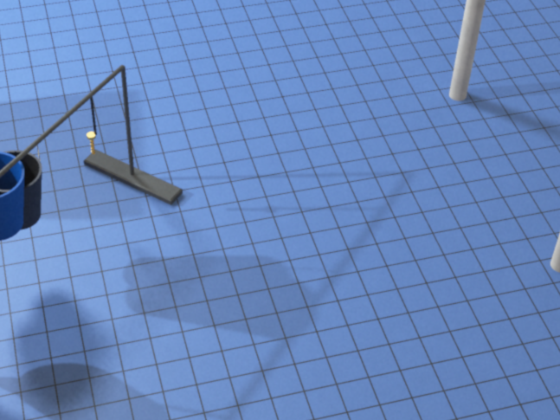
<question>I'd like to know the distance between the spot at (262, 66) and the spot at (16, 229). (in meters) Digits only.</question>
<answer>0.6</answer>
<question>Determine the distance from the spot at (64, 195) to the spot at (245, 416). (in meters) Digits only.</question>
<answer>0.46</answer>
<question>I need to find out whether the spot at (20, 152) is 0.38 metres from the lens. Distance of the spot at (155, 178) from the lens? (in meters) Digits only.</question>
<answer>1.6</answer>
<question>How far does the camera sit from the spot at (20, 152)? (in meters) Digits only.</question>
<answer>1.39</answer>
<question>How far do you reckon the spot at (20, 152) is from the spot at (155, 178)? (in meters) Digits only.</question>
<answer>0.26</answer>
